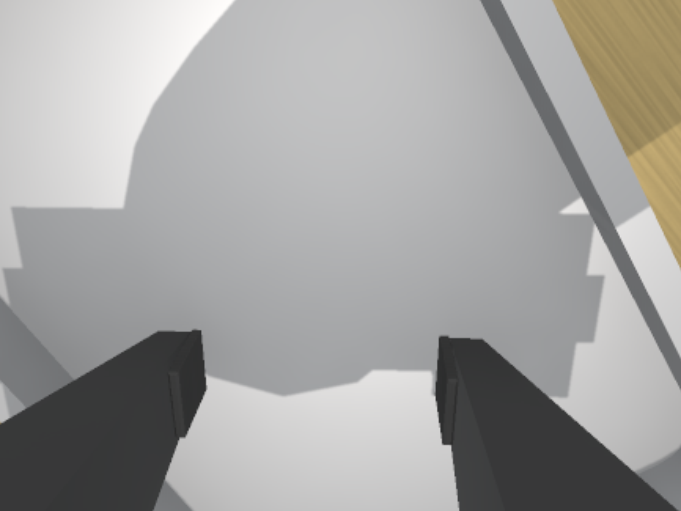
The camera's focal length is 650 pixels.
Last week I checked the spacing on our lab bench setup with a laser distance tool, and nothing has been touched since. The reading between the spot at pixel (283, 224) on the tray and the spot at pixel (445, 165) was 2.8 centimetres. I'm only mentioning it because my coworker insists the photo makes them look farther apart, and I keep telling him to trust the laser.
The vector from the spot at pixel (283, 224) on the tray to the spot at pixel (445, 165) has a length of 2.8 centimetres.
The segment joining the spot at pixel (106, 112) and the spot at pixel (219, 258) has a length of 2.9 centimetres.
